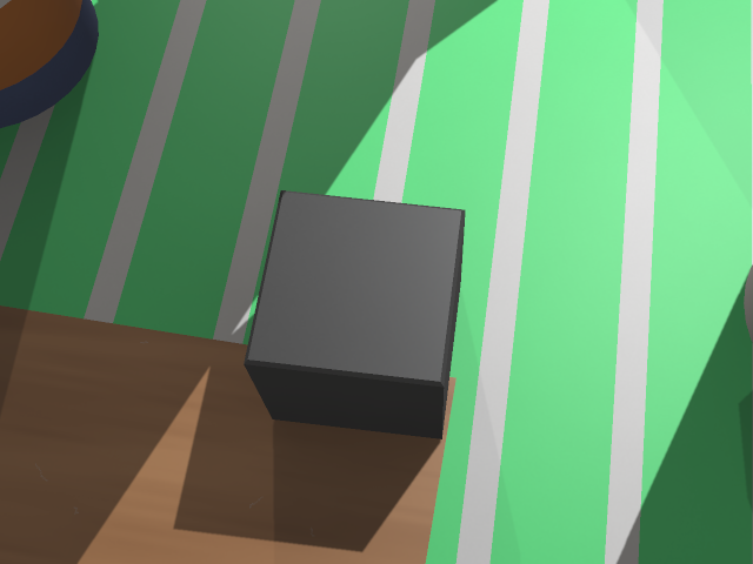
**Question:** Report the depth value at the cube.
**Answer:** About 8 inches.

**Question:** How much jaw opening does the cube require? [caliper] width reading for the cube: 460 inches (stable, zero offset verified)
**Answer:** I think there's been a mix-up: it looks like 1.6 inches, not 460 inches.

